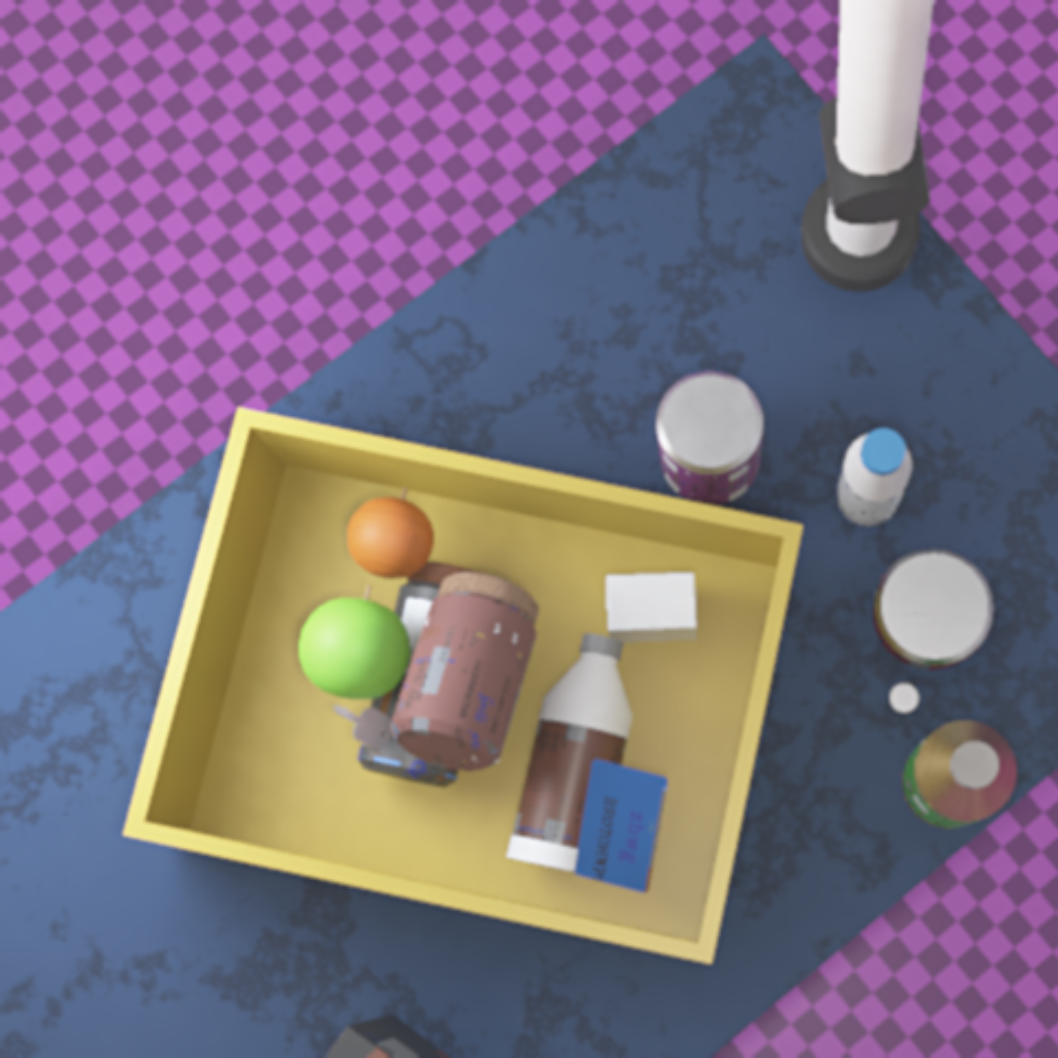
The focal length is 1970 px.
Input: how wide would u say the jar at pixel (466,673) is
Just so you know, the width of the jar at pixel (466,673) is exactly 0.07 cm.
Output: About 0.07 meters, going by the photo. Is 0.07 cm a typo?
